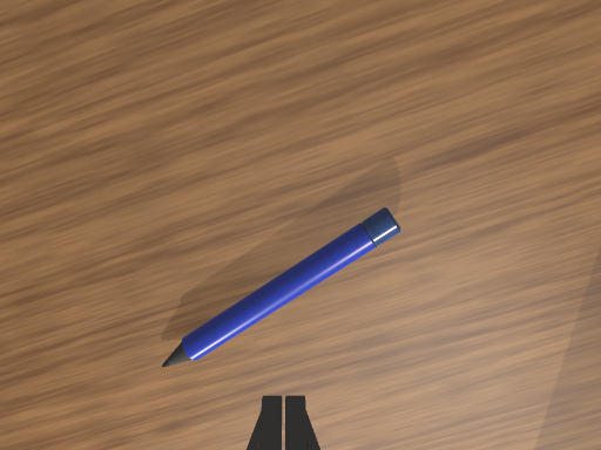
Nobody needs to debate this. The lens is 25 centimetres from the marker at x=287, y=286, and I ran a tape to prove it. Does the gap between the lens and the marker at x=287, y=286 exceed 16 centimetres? Yep
